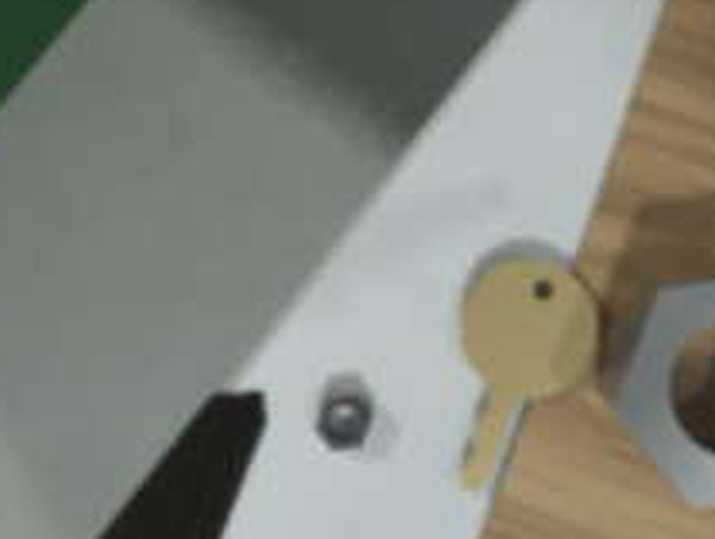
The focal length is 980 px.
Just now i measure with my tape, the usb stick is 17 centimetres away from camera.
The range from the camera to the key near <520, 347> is 19 centimetres.
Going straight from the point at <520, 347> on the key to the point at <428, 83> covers 62.9 centimetres.
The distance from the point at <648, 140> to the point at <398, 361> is 6.7 centimetres.
